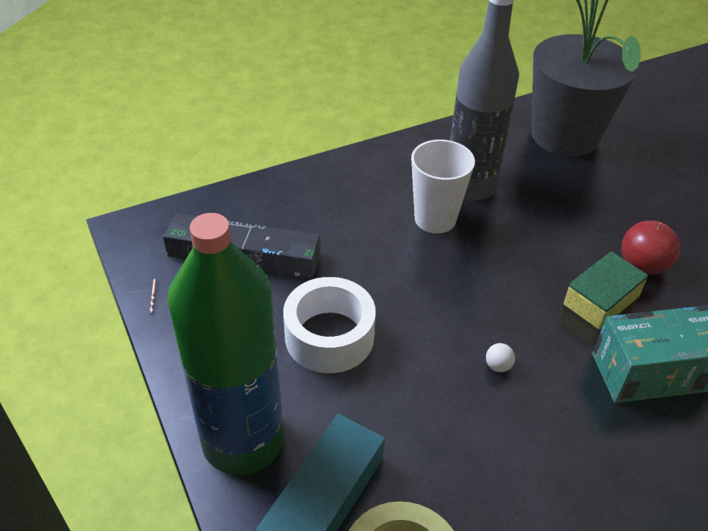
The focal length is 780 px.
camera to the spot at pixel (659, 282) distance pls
100.3 centimeters

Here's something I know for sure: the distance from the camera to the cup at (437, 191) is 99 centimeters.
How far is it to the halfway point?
49.5 centimeters

